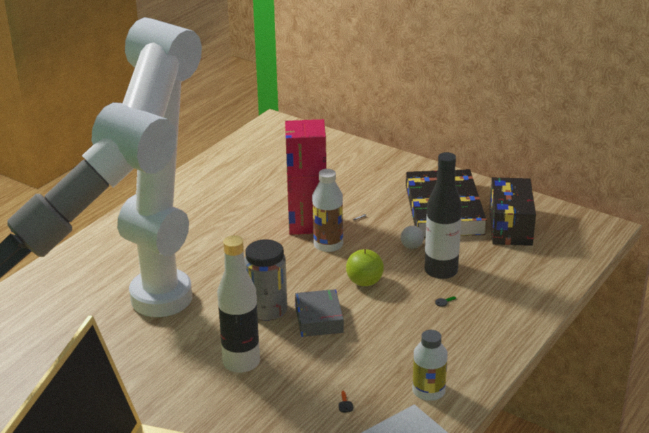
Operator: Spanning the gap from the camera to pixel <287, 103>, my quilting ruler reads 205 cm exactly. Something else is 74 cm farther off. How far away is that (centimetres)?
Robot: 279
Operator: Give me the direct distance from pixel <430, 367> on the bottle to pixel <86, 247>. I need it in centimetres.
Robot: 59
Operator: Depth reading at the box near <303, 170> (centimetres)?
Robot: 162
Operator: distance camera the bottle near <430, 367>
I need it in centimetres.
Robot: 134
